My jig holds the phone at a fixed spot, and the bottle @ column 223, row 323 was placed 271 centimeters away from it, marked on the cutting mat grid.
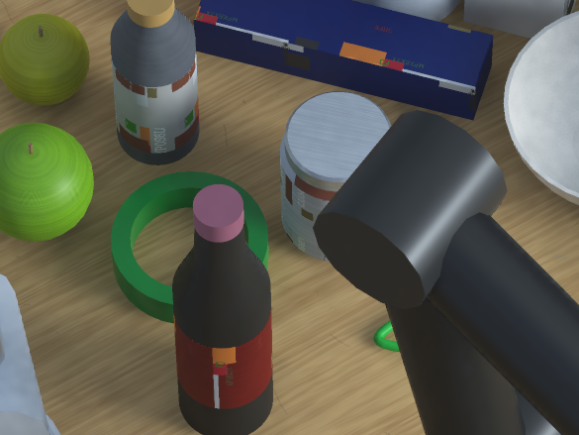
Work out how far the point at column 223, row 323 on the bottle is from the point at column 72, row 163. 21 centimeters
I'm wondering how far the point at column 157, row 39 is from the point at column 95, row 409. 24 centimeters
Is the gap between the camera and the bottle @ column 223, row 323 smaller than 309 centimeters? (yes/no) yes
